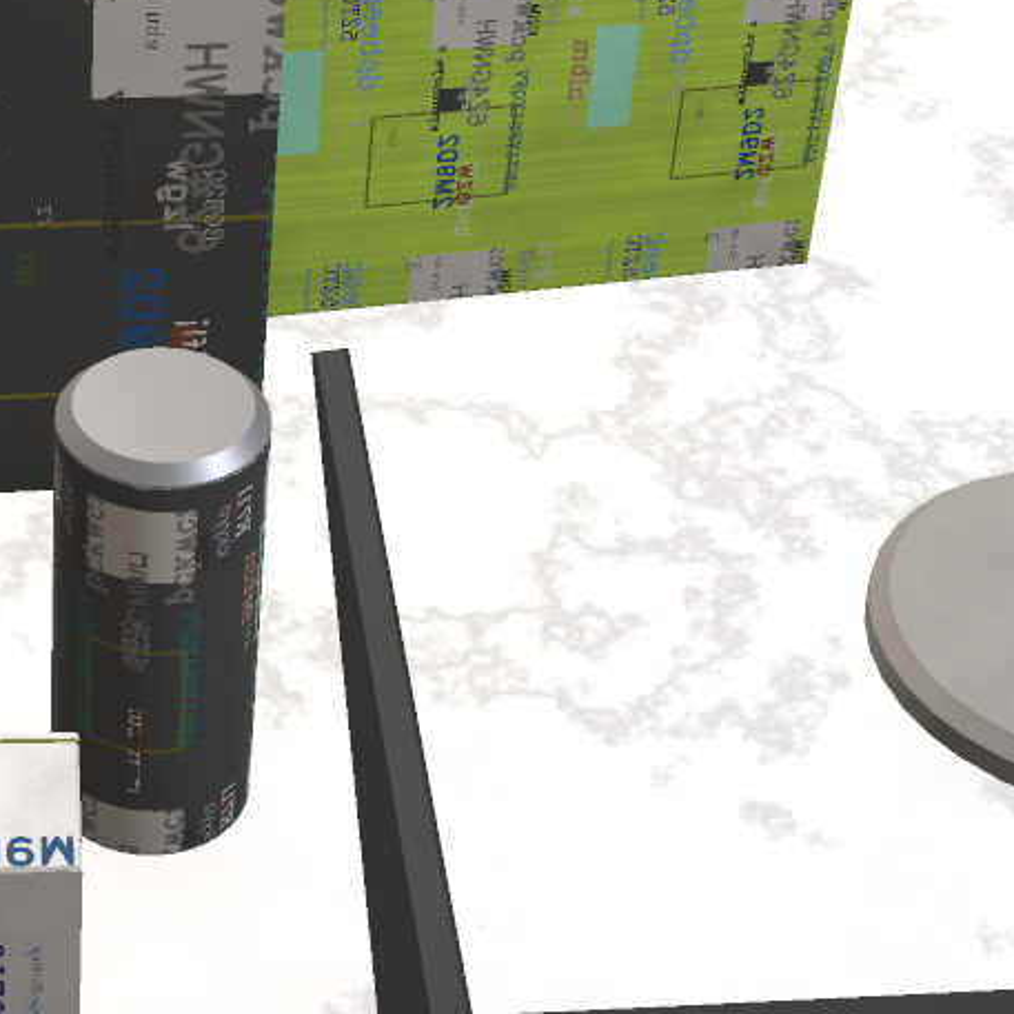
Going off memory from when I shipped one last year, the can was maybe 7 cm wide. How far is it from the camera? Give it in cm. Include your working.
Actual span ≈ 5.1 cm
Opposite edges: (54, 601), (258, 603)
Span in the image = √((258 - 54)² + (603 - 601)²) = 204 px
Focal length ≈ 3520 px
Distance = focal length × actual span / span in the image = 3520 × 5.1 / 204 = 88.0 cm
